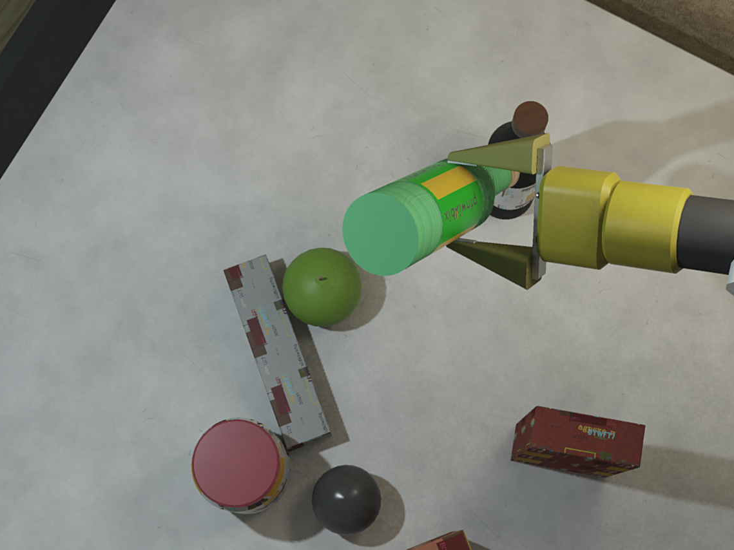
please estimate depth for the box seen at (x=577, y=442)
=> 106.7 cm
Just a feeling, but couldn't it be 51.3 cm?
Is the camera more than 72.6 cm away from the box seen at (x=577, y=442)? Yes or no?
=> Yes
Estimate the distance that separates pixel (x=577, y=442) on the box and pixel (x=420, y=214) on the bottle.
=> 30.9 cm
